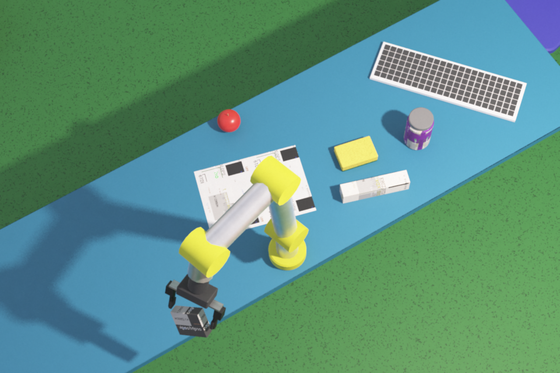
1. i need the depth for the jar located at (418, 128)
2.69 m
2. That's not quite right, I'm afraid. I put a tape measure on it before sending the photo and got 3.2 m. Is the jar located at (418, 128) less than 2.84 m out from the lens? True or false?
false
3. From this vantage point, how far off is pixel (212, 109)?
4.36 m
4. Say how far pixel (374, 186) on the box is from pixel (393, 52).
0.54 m
